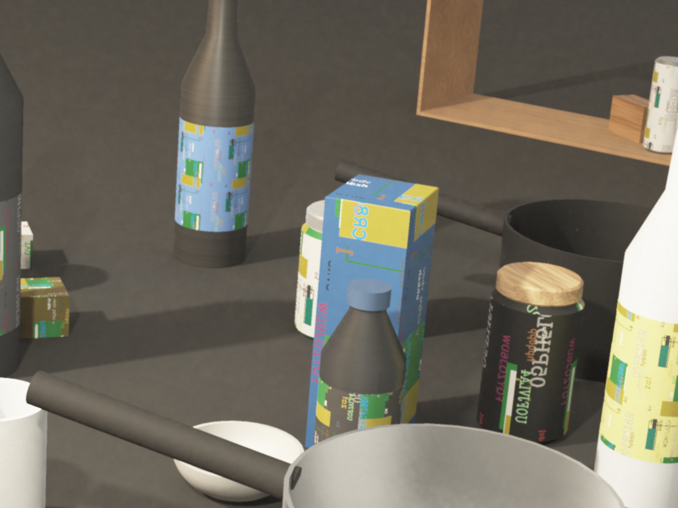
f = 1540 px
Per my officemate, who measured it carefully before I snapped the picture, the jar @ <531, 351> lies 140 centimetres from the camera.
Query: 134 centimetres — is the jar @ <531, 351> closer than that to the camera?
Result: nope
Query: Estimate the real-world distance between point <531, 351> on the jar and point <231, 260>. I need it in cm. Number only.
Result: 55.2
